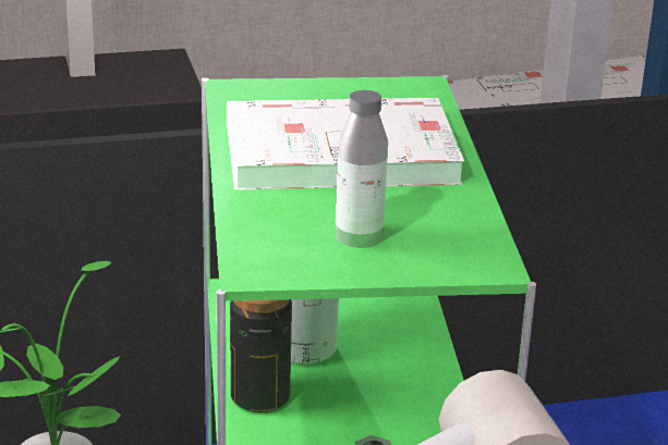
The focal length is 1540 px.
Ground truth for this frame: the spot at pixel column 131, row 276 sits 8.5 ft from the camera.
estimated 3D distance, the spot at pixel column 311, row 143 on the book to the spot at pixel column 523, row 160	3 ft
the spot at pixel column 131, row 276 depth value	8.5 ft
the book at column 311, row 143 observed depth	5.9 ft
